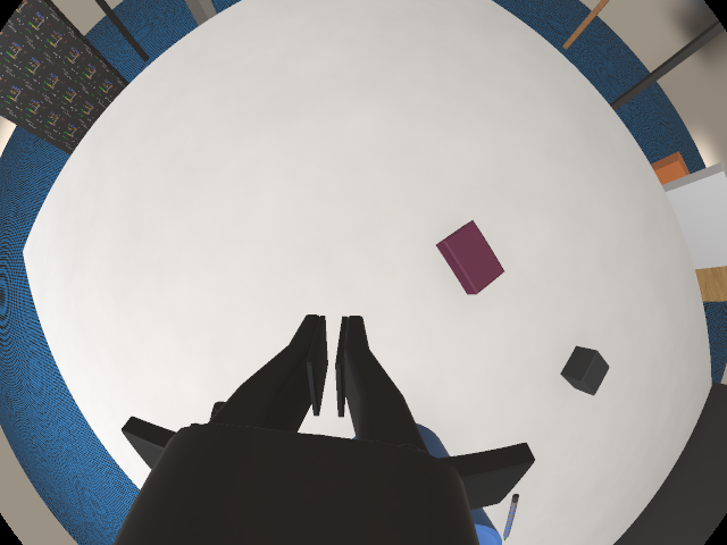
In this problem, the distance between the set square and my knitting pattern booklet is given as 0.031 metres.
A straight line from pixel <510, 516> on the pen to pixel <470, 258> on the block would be 0.278 metres long.
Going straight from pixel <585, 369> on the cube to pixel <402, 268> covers 0.182 metres.
